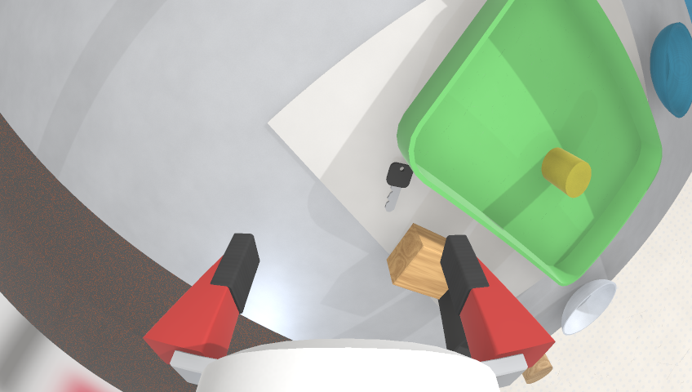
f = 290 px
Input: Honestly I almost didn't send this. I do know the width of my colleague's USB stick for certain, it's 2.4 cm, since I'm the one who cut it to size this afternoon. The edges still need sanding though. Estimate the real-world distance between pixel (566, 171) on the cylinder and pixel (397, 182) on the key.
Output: approx 15 cm
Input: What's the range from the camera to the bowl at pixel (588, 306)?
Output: Roughly 34 cm from the viewpoint.
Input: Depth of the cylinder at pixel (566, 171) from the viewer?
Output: The camera is 19 cm from the cylinder at pixel (566, 171).
